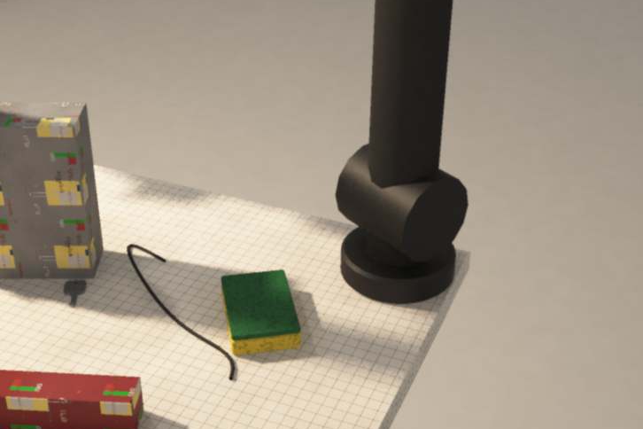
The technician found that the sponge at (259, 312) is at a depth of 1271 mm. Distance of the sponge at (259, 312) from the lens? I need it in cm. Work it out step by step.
Depth = 127.1 cm (as stated)
Answer: 127.1 cm
